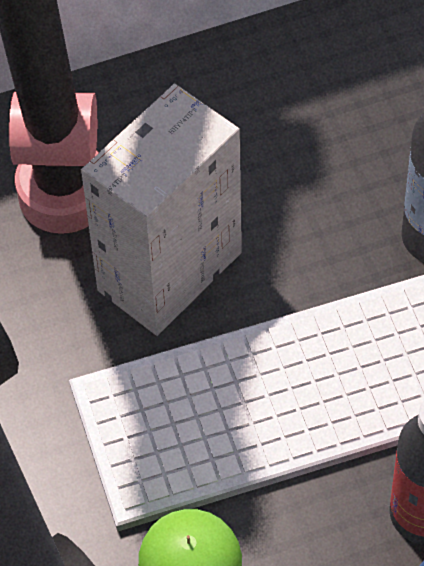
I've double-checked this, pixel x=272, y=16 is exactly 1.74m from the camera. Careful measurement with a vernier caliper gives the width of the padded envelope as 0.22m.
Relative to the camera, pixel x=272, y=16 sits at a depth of 1.74m.
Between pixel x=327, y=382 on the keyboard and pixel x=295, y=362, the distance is 0.03m.
